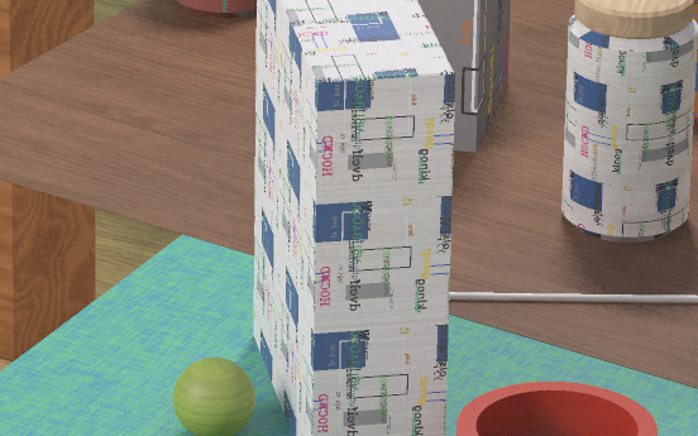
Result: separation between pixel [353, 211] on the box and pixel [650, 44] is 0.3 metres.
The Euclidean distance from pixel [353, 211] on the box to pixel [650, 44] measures 0.3 metres.
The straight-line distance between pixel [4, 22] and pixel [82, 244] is 0.3 metres.
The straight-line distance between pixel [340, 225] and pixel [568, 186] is 0.3 metres.
